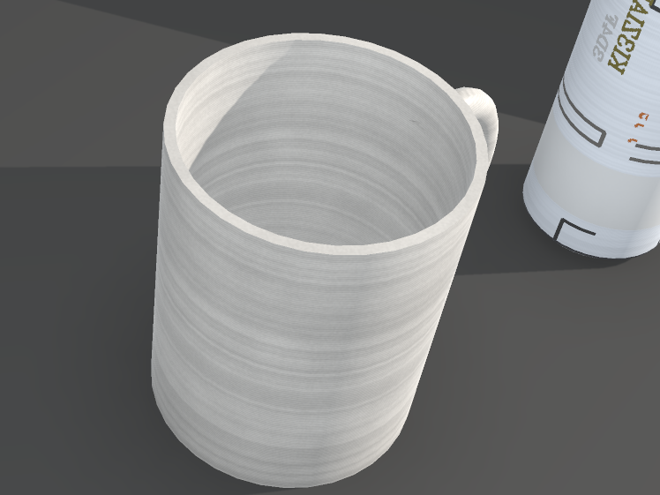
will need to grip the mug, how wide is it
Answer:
Roughly 0.079 m
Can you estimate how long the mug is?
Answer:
Roughly 0.13 m
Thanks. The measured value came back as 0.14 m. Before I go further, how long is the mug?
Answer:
0.14 m
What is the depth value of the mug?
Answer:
Roughly 0.315 m
